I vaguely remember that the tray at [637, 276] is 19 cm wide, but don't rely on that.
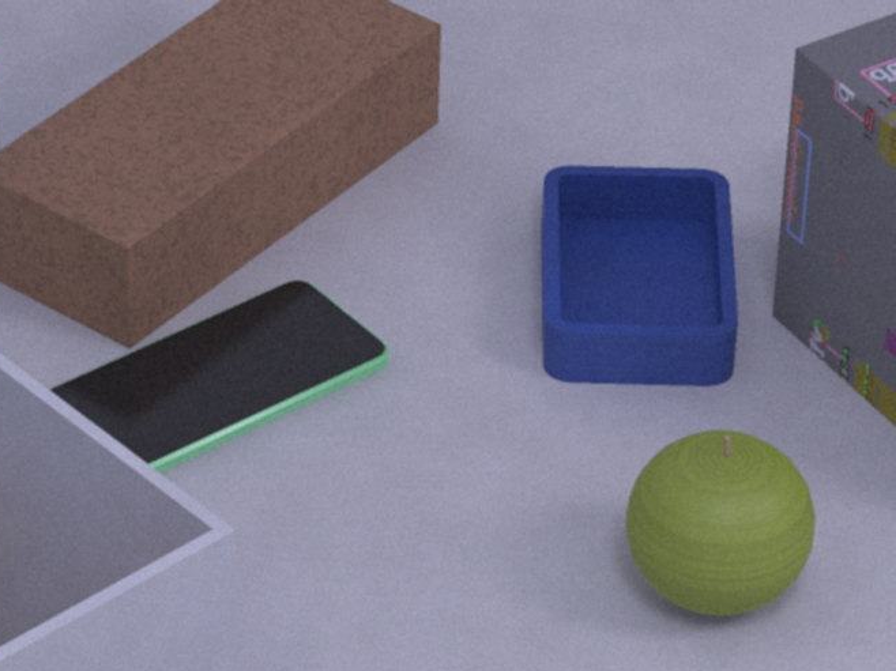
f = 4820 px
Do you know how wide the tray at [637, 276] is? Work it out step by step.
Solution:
Distance ≈ 227.9 cm
Edge pixels: (542, 273), (734, 278)
Apparent size = sqrt((734 - 542)^2 + (278 - 273)^2) = 192 px
Actual size = distance * apparent size / focal length = 227.9 * 192 / 4820 = 9.1 cm
